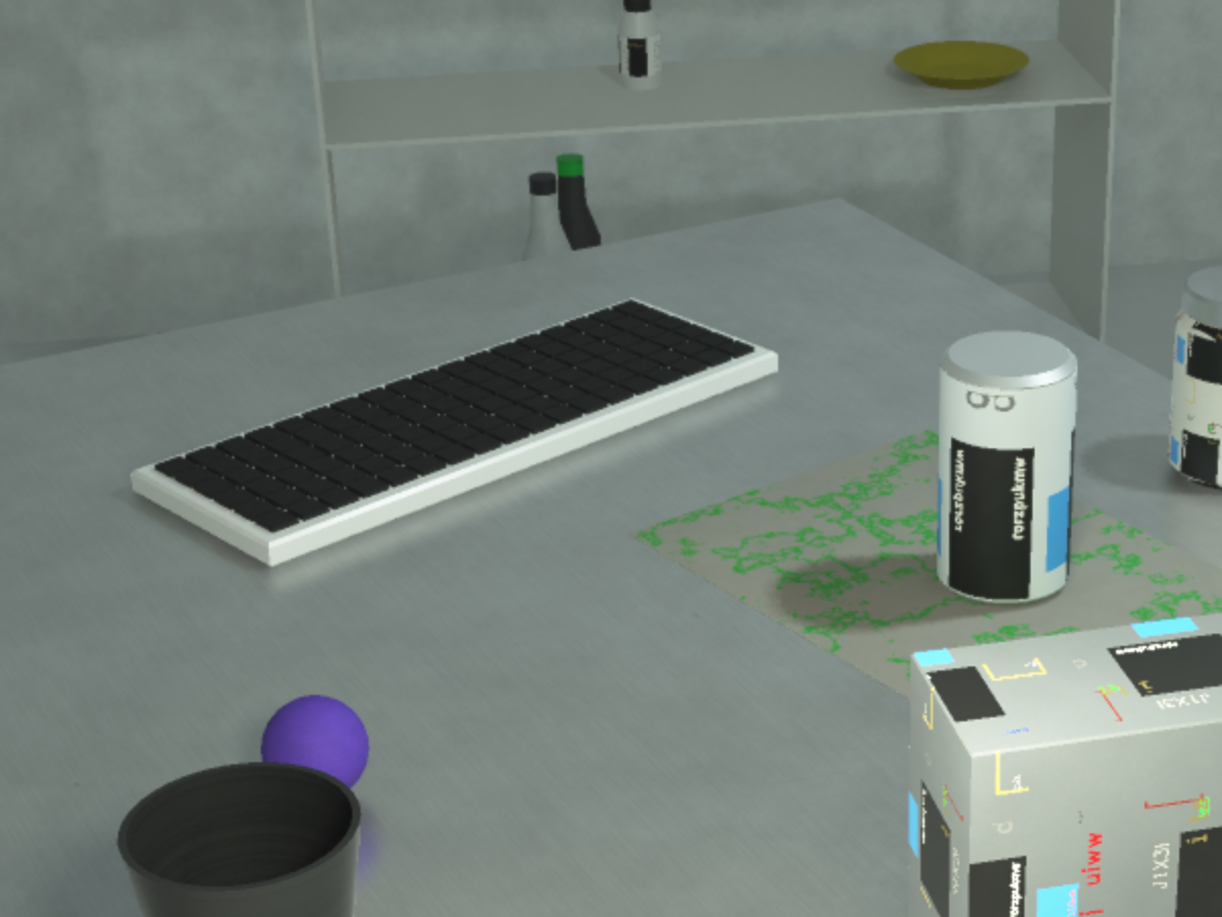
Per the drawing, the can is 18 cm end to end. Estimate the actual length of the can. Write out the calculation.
Physical size = 18.0 cm (your figure)
There's nothing to calculate: the length is 18.0 cm.
